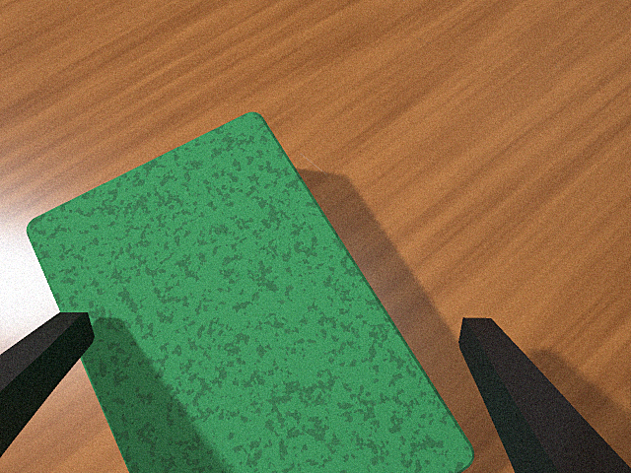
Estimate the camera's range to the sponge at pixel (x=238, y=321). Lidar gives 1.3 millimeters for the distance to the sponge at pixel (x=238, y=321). It looks closer to 99 millimeters, so I'd double-check that 1.3 millimeters.
